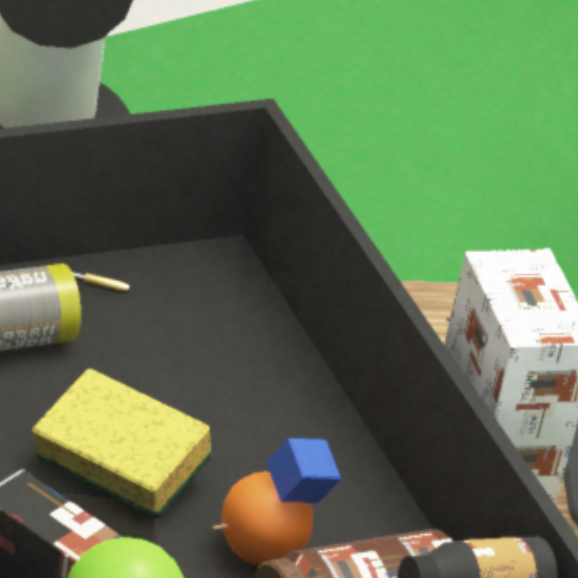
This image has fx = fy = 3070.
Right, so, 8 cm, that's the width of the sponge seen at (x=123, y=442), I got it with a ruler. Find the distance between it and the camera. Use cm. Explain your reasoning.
Actual size = 8.0 cm (from the question)
Edge pixels: (99, 488), (144, 397)
Apparent size = √((144 − 99)² + (488 − 397)²) = 102 px
Depth = focal length × actual size ÷ apparent size = 3070 × 8.0 ÷ 102 = 240.8 cm
